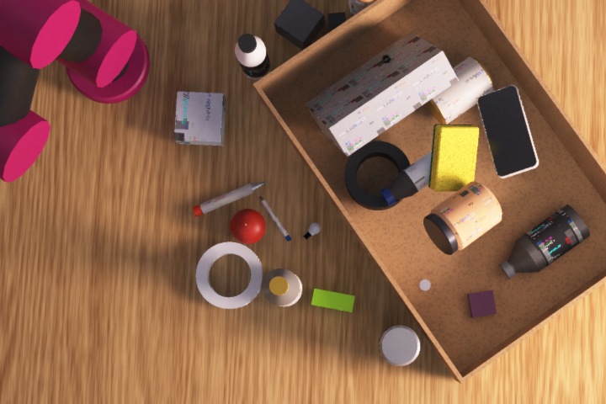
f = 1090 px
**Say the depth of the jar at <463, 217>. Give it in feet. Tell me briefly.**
Somewhere near 5.7 ft.

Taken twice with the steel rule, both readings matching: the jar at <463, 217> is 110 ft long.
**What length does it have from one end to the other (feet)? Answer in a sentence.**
That 110 ft doesn't fit this picture. I'd estimate 0.4 ft.

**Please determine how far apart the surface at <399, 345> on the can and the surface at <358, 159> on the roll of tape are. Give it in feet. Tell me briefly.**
Close to 1.1 ft.

